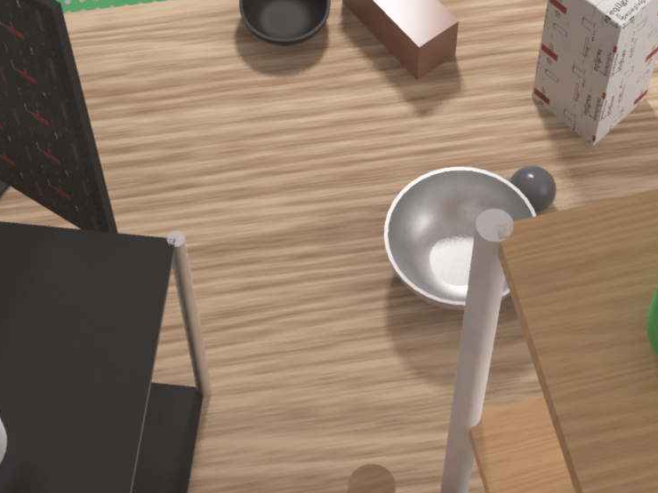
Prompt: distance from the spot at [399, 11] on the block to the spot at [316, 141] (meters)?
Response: 0.14 m

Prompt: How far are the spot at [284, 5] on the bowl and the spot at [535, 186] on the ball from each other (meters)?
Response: 0.31 m

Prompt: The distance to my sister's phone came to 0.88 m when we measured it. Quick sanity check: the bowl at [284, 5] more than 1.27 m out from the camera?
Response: Yes

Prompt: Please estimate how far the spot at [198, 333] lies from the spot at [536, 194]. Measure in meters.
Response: 0.34 m

